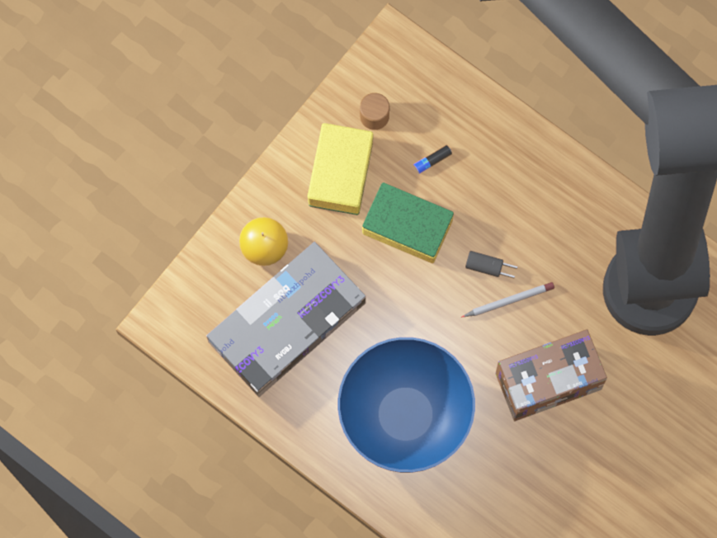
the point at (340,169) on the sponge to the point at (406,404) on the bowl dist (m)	0.31
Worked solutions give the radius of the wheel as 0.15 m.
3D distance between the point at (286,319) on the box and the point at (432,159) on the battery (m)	0.28
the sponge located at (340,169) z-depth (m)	2.83
